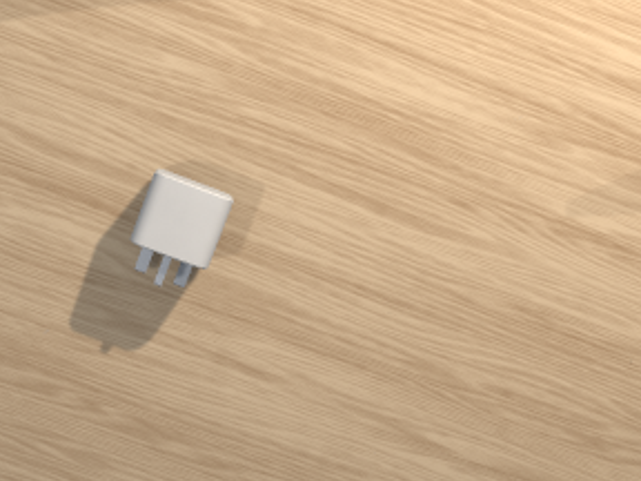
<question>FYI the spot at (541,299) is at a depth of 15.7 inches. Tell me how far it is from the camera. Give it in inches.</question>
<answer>15.7 inches, going by the figure you gave.</answer>
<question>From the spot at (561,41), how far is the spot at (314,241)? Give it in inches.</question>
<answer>It comes to 5.4 inches.</answer>
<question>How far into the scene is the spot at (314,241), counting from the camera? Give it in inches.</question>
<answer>The depth is 15 inches.</answer>
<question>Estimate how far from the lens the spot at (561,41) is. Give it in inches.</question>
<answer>15.1 inches.</answer>
